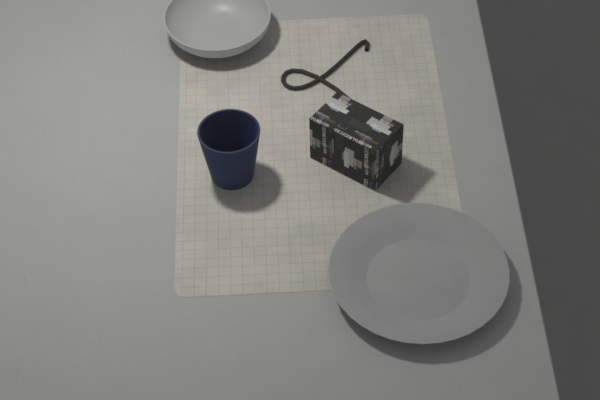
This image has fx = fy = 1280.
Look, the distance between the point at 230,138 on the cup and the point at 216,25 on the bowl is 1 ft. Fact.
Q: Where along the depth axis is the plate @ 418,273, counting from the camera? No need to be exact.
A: 6 ft
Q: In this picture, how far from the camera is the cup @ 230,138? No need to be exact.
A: 6 ft
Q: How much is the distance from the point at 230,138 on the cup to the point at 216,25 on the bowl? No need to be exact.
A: 1 ft
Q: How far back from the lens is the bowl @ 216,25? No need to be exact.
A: 7 ft
